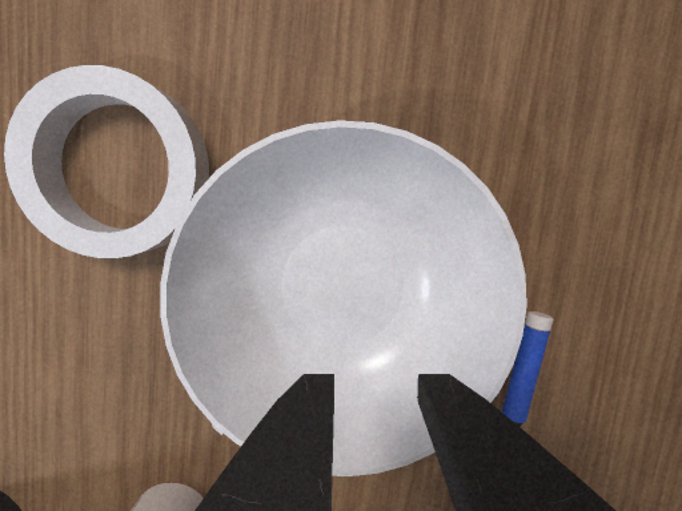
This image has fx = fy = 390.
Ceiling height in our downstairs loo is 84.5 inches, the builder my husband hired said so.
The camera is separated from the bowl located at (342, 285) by 9.9 inches.
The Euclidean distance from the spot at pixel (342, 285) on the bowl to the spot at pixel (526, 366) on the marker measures 5.1 inches.
